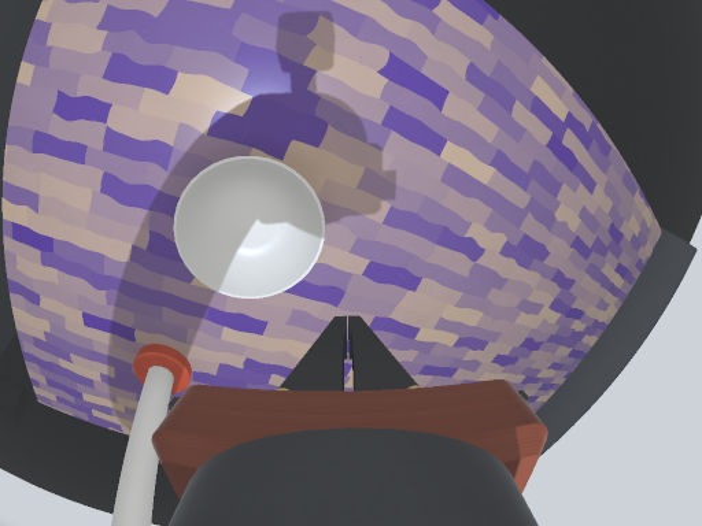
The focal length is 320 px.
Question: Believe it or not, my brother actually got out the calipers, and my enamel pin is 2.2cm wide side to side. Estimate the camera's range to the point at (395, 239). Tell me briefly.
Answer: The camera sees the point at (395, 239) at a depth of 38.7cm.

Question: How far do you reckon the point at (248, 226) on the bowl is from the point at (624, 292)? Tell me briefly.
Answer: Going straight from the point at (248, 226) on the bowl to the point at (624, 292) covers 90.4cm.

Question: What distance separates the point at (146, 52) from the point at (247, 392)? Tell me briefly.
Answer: Between the point at (146, 52) and the point at (247, 392), the distance is 33.5cm.

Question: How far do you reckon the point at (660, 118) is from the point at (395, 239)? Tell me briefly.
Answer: The 3D distance between the point at (660, 118) and the point at (395, 239) comes to 261.8cm.

